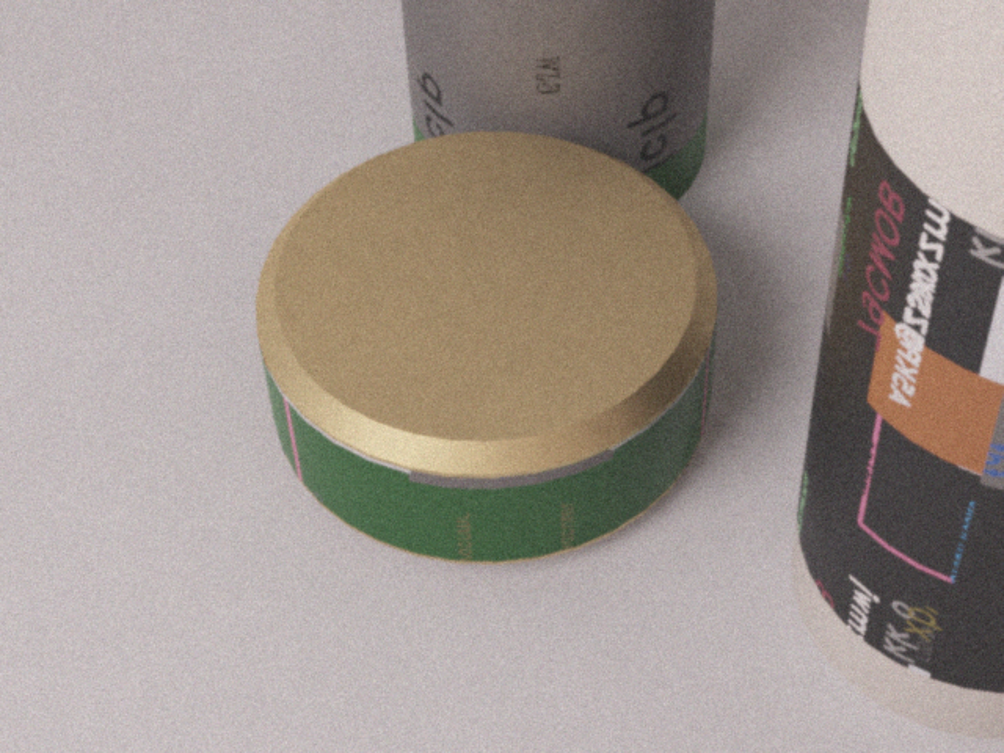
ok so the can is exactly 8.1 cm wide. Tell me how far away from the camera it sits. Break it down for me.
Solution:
Real span = 8.1 cm (as stated)
Opposite edges: (261, 348), (714, 348)
Span in pixels = 714 - 261 = 453 px
Focal length ≈ 1940 px
Distance from the camera = focal length × real span / span in pixels = 1940 × 8.1 / 453 = 34.7 cm
